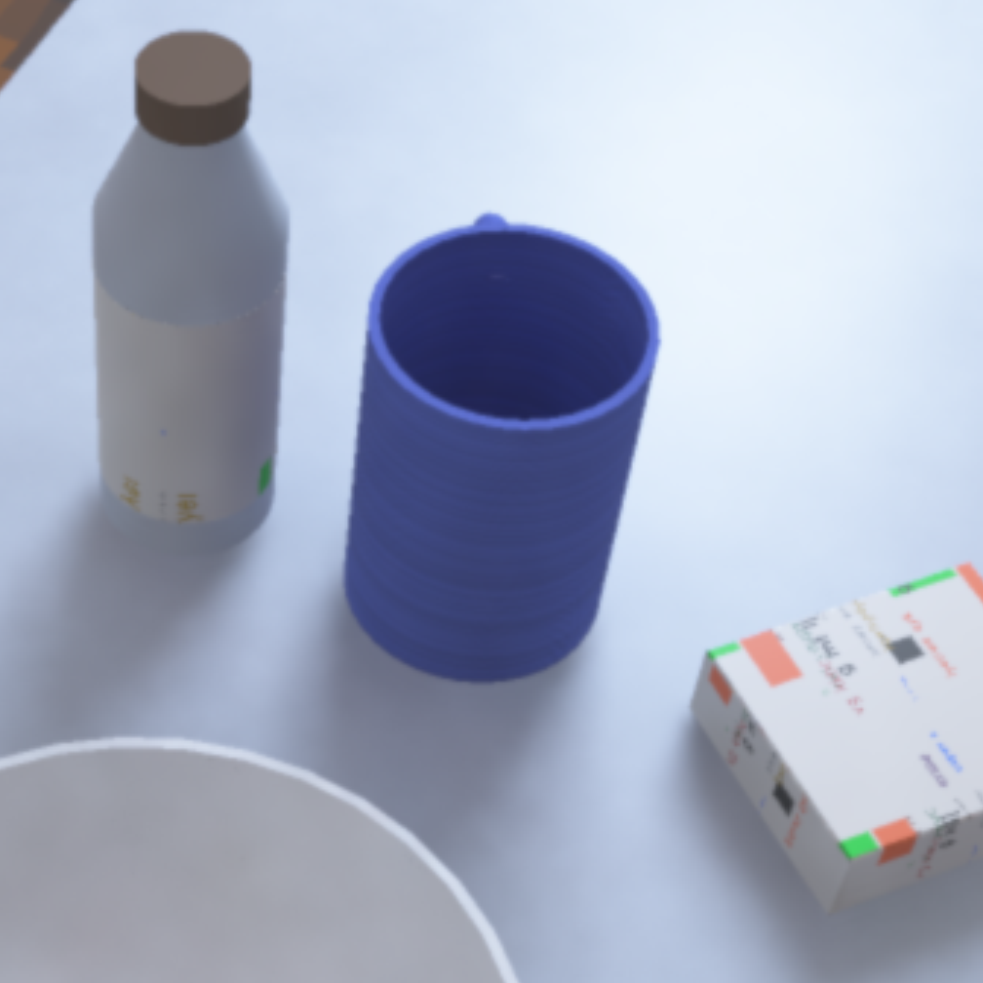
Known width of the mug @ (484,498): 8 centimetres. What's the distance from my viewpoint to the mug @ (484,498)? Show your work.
Physical size = 8.0 cm (as stated)
Opposite edges: (357, 420), (628, 482)
Size in the image = sqrt((628 - 357)^2 + (482 - 420)^2) = 278 px
Focal length: about 2400 px
Distance = focal length * physical size / size in the image = 2400 * 8.0 / 278 = 69.1 cm
